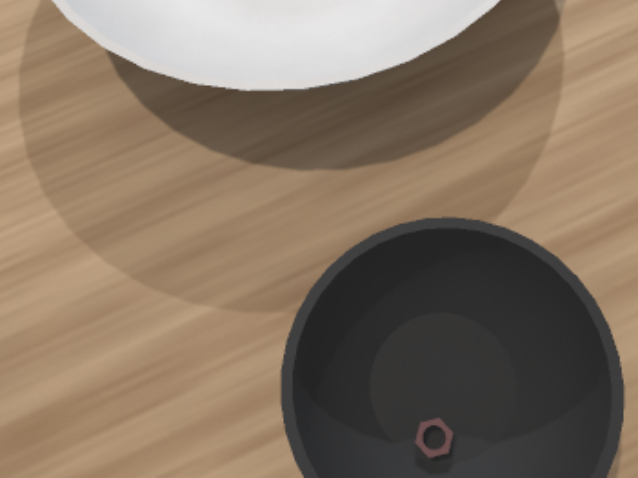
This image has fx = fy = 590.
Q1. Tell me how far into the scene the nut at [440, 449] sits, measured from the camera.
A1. About 16.2 cm

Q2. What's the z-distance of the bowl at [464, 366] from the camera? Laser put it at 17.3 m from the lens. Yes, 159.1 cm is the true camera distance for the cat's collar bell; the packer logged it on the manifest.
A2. That 17.3 m doesn't fit this picture. I'd estimate 17.3 cm.

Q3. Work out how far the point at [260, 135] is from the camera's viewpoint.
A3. About 21 cm

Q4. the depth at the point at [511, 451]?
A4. About 16.1 cm

